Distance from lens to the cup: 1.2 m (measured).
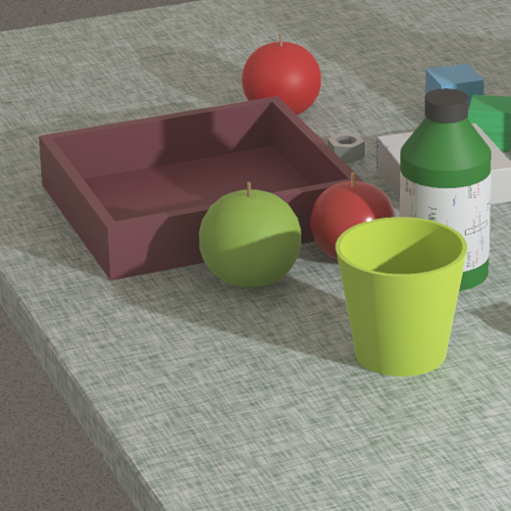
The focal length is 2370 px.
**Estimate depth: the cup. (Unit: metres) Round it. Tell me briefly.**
Using the given value, 1.2 m.

